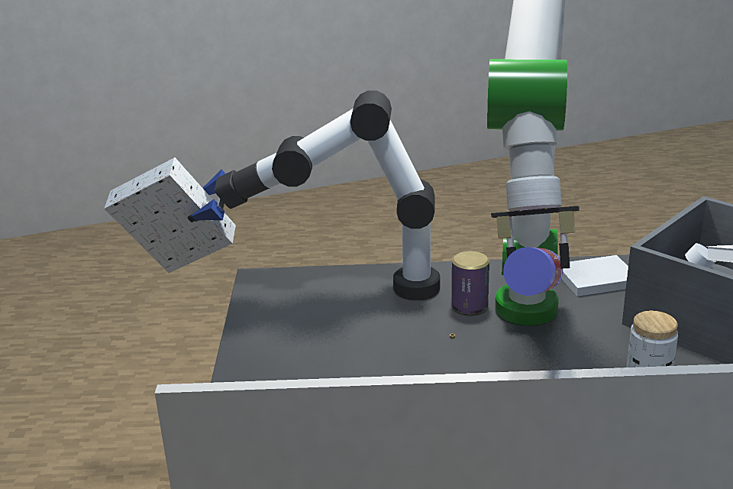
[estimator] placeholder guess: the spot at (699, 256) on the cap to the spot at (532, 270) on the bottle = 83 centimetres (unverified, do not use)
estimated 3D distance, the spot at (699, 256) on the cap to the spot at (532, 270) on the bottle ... 75.4 centimetres
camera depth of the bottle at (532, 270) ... 111.7 centimetres
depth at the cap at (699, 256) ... 173.4 centimetres
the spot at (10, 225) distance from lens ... 385.8 centimetres
